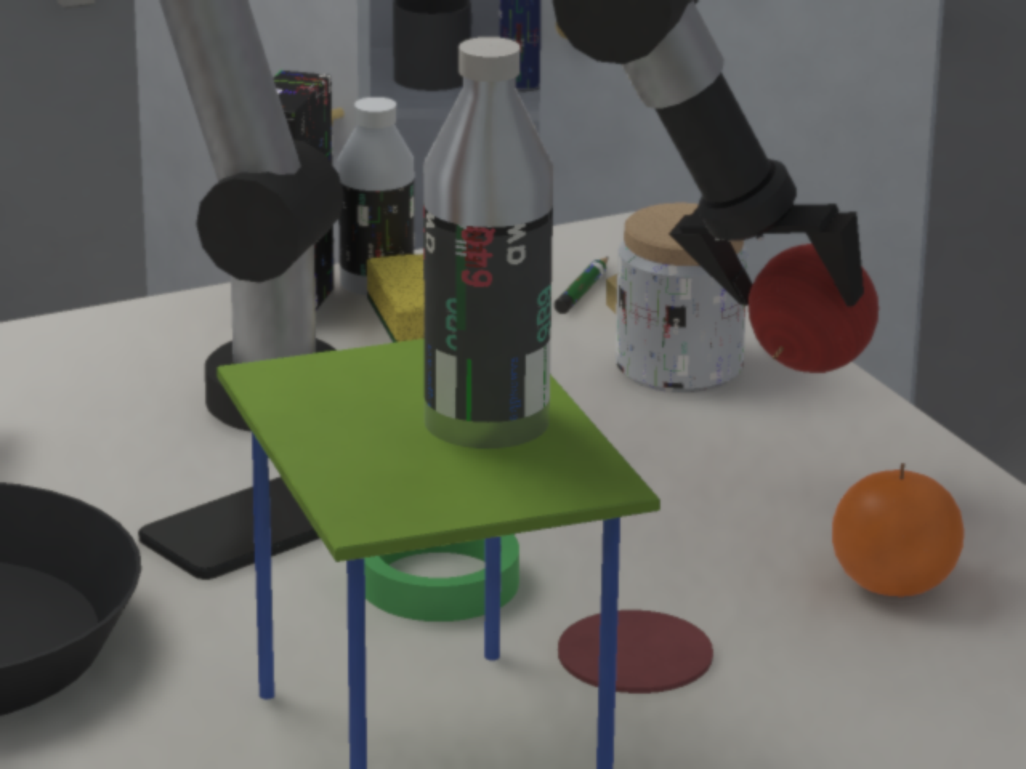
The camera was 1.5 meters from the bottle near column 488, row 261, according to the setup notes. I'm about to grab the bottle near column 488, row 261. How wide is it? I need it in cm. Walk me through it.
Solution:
Depth ~ 150.0 cm (your figure)
Opposite edges: (424, 242), (552, 242)
Apparent span = 552 - 424 = 128 px
Focal length ~ 3040 px
Actual span = depth * apparent span / focal length = 150.0 * 128 / 3040 = 6.3 cm
